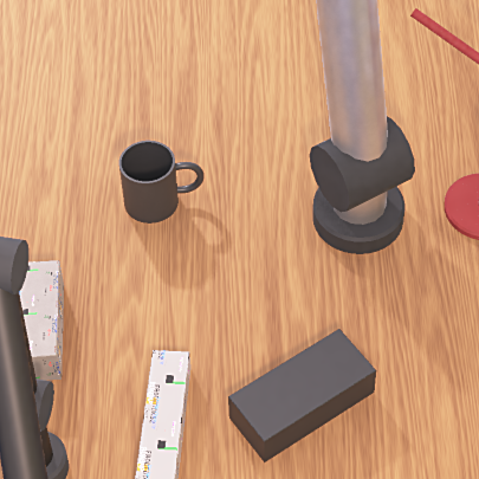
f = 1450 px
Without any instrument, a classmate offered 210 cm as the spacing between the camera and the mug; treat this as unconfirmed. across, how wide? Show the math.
Depth ~ 192.4 cm
Edges: (124, 151), (177, 203)
Span in pixels = sqrt((177 - 124)**2 + (203 - 151)**2) = 74 px
Actual span = depth * span in pixels / focal length = 192.4 * 74 / 1450 = 9.8 cm
